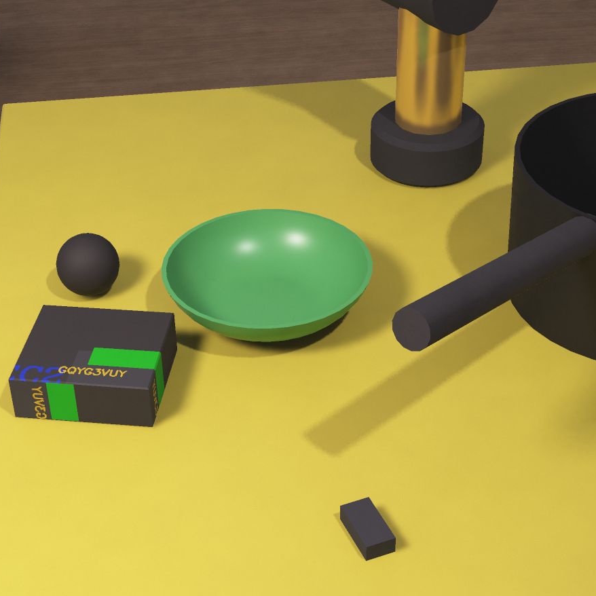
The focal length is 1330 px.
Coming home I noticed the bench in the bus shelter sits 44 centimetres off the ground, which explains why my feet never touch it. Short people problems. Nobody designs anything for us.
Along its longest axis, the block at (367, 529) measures 3.3 centimetres.
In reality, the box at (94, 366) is 8.7 centimetres wide.
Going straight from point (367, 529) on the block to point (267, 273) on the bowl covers 24 centimetres.
